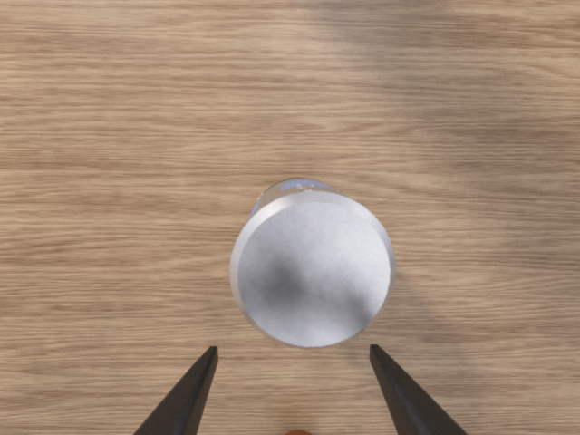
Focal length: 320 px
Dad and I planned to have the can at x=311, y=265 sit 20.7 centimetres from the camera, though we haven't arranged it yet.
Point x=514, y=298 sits 26.2 centimetres from the camera.
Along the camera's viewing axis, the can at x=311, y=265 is 13.5 centimetres out.
